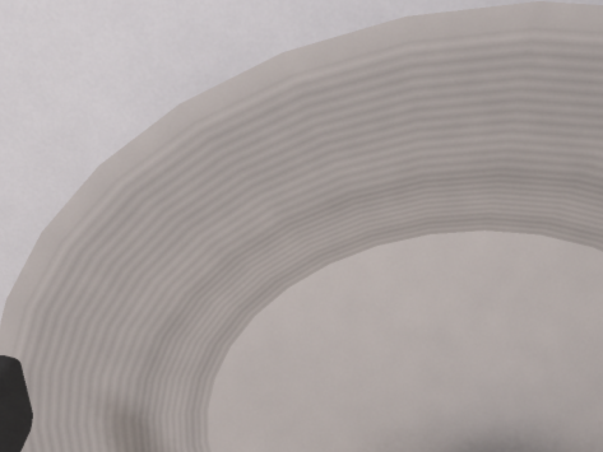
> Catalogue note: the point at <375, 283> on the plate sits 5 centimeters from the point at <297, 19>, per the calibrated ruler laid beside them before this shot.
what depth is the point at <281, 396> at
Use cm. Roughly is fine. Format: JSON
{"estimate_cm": 14}
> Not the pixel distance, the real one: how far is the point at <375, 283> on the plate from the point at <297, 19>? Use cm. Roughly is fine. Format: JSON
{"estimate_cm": 5}
